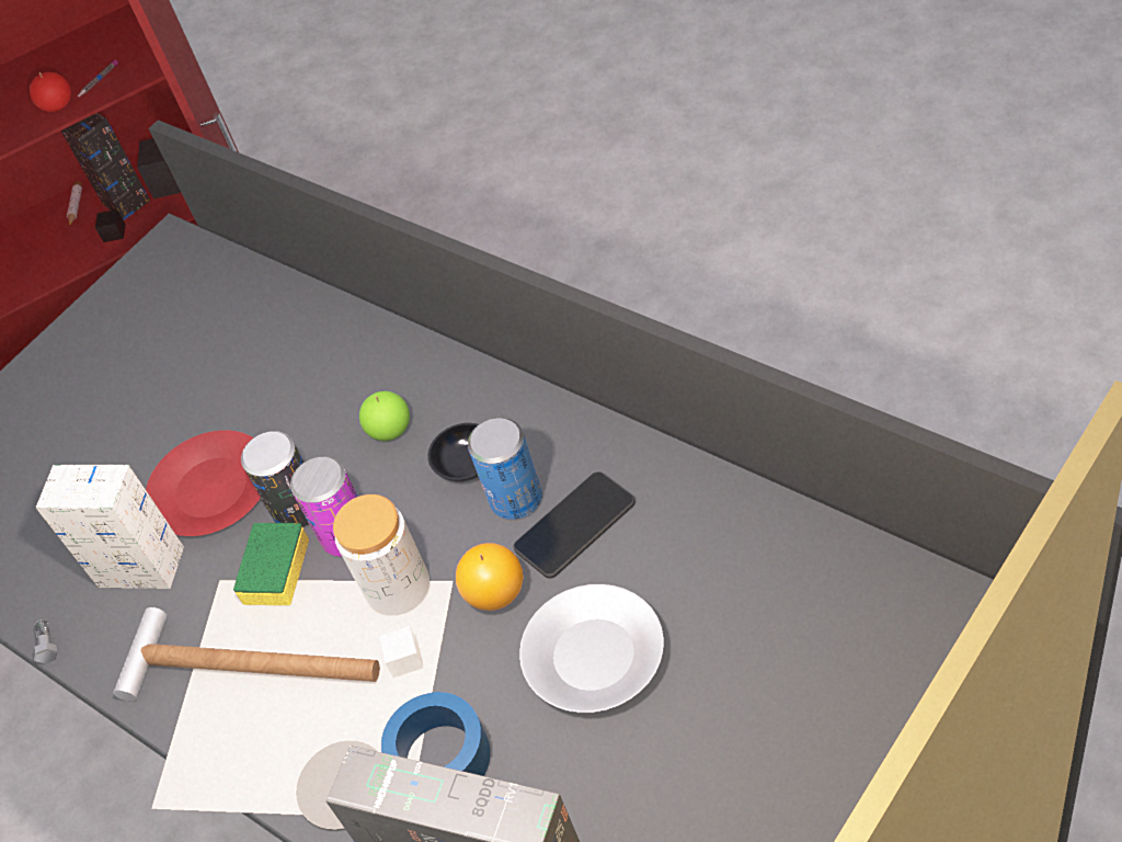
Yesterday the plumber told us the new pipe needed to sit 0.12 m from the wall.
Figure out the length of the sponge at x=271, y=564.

approximately 0.1 m

